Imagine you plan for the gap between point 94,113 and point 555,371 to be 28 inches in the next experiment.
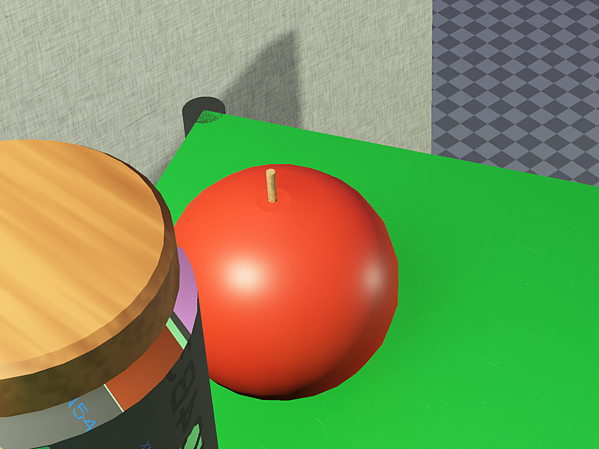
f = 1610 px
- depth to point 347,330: 17.3 inches
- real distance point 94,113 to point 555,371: 25.6 inches
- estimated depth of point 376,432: 18.2 inches
